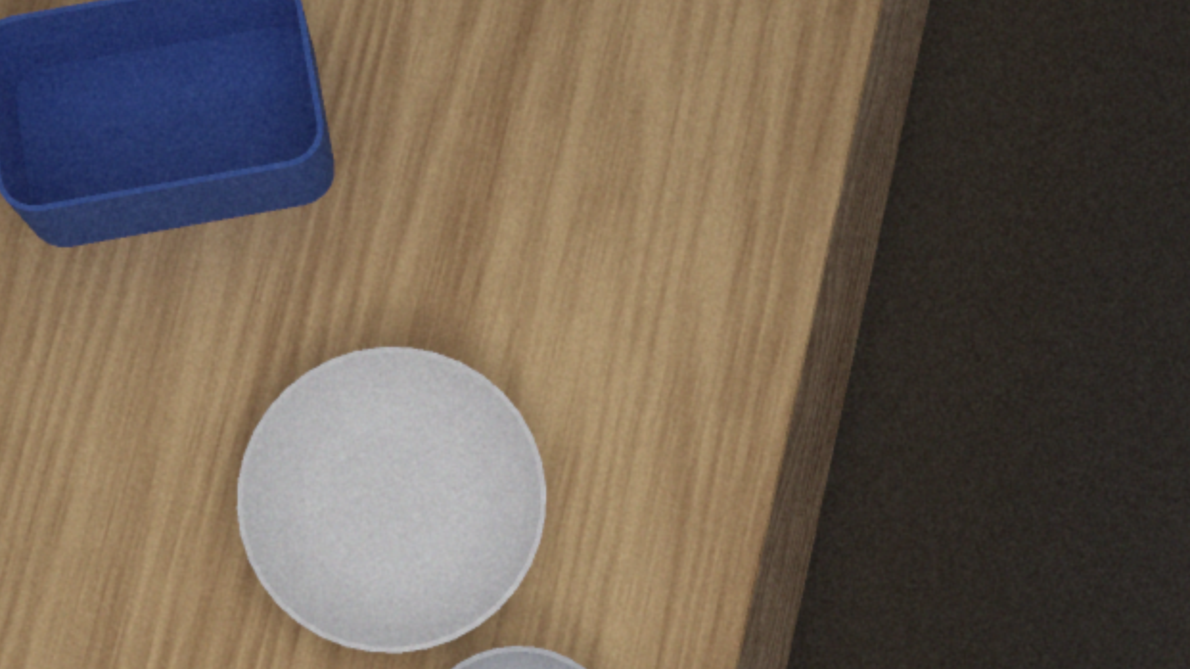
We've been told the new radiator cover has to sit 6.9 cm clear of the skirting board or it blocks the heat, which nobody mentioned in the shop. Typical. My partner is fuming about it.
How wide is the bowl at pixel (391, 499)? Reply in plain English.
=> Just about 17 cm.
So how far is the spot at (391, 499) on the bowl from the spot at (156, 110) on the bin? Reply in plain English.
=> The distance is about 27.2 cm.
